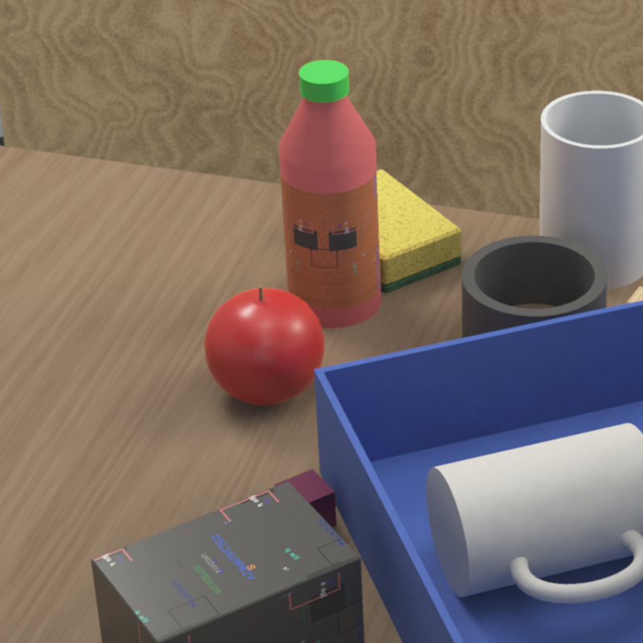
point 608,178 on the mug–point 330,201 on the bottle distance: 18 cm
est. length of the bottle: 18 cm
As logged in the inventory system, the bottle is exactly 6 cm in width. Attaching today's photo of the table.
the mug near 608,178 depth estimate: 145 cm
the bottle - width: 6 cm
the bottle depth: 141 cm
